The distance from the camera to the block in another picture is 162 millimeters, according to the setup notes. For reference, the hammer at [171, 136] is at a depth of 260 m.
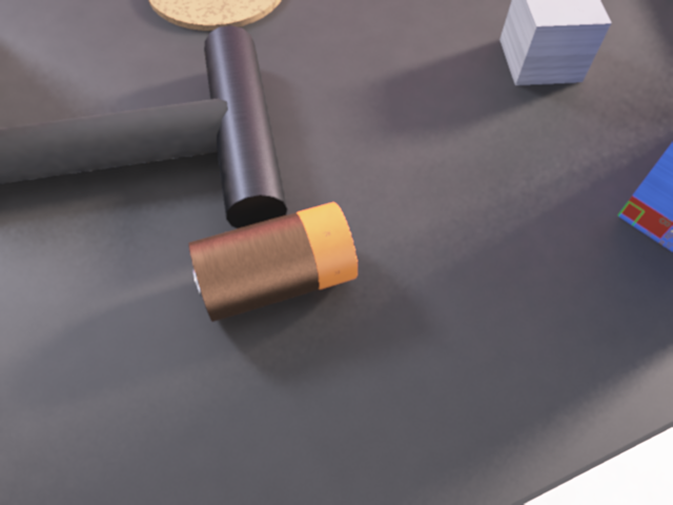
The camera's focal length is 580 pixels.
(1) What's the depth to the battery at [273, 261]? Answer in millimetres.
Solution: The battery at [273, 261] sits about 218 millimeters away.
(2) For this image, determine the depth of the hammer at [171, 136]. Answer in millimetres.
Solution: That 260 m doesn't fit this picture. I'd estimate 264 millimeters.
